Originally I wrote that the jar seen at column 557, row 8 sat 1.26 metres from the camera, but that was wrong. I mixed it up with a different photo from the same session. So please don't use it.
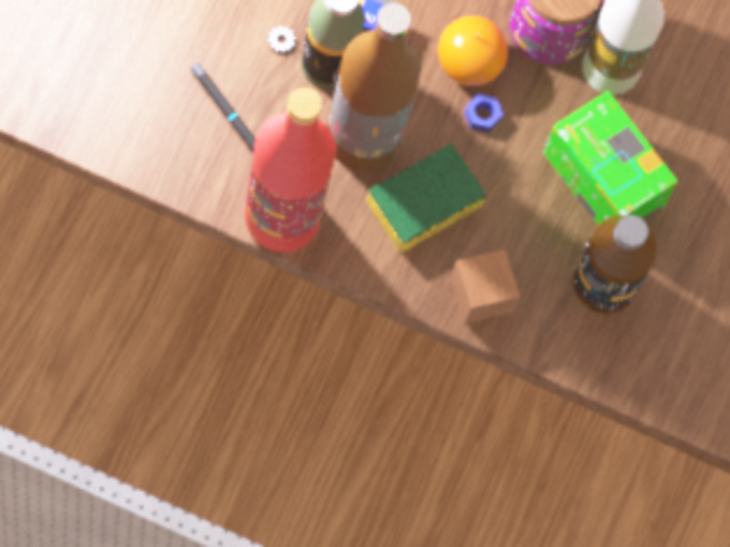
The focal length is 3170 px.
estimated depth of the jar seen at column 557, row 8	3.14 metres.
